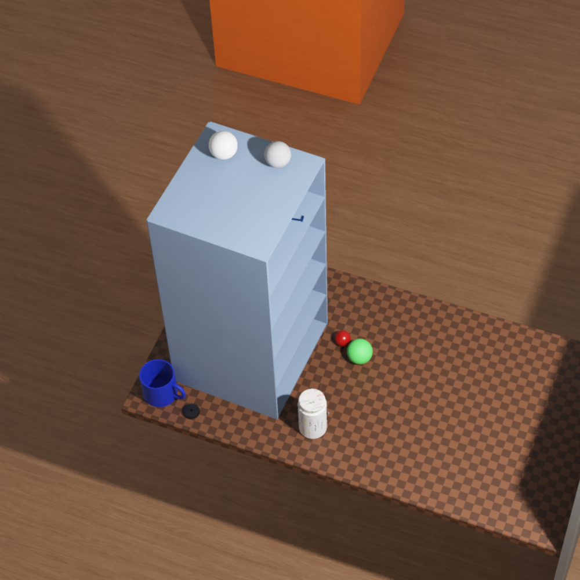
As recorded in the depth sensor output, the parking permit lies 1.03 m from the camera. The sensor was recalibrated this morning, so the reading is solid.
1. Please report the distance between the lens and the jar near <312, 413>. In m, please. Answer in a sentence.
The jar near <312, 413> has a depth from the camera of 3.81 m.
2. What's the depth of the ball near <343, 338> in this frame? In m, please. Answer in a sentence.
The ball near <343, 338> is at a depth of 4.04 m.
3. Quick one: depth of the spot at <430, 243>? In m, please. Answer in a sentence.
Relative to the camera, the spot at <430, 243> sits at a depth of 5.16 m.
